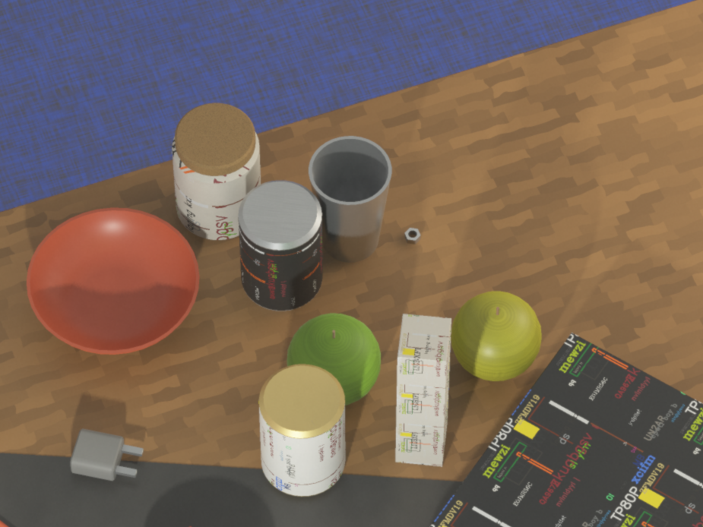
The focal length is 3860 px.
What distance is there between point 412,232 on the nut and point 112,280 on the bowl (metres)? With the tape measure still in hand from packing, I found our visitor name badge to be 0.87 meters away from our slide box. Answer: roughly 0.28 meters
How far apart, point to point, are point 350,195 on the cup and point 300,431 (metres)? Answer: roughly 0.31 meters
